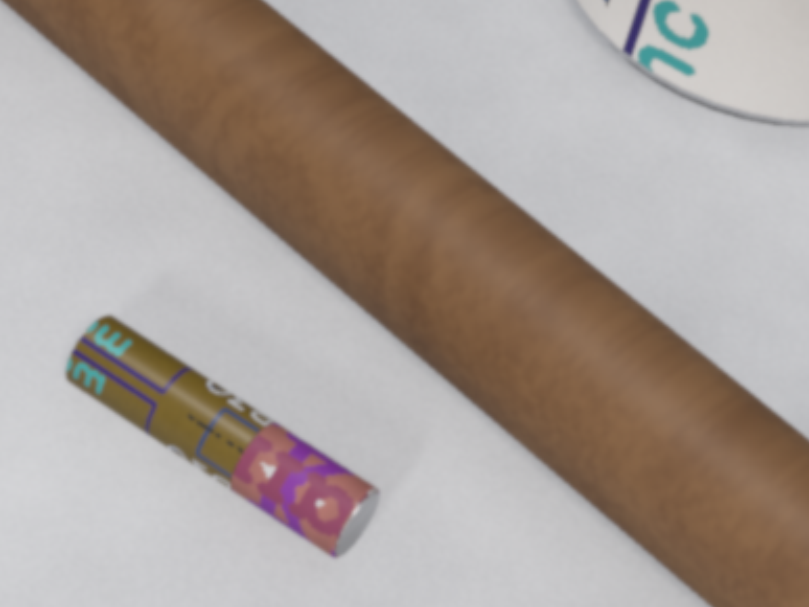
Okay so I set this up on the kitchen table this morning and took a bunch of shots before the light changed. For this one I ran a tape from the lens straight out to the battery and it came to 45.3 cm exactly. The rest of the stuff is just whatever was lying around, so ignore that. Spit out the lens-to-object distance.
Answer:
45.3 cm
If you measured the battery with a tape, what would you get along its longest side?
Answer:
5.5 cm
